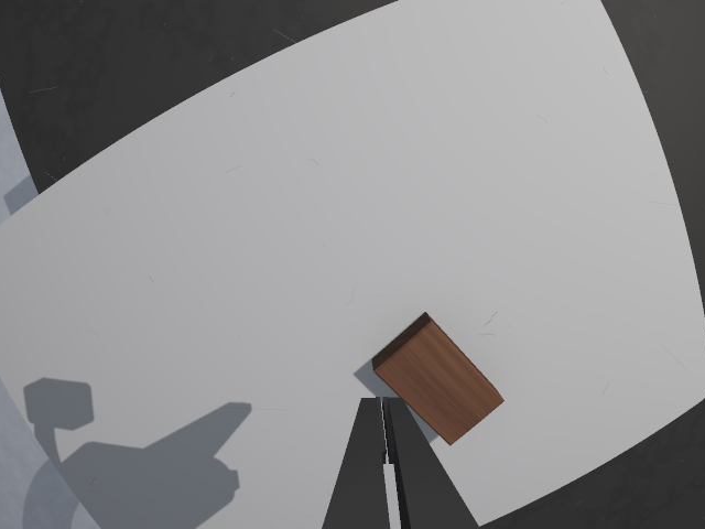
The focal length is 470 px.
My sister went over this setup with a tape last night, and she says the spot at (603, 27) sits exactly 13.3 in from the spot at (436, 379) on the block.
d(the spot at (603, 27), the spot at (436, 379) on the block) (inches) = 13.3
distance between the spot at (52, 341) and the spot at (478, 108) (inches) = 17
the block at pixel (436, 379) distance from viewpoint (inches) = 14
